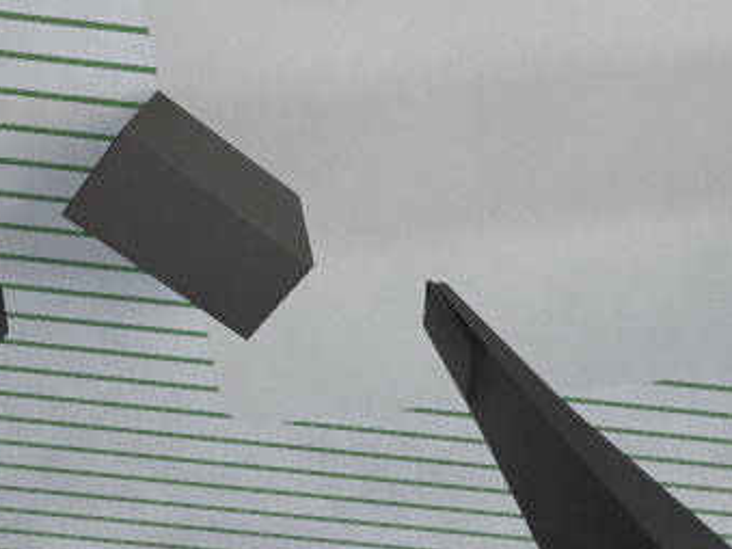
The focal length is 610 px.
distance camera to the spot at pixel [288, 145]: 10 inches.
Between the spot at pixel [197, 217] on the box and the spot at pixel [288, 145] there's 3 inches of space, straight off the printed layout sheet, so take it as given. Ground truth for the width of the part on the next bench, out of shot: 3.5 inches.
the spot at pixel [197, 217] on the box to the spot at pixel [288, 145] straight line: 3 inches.
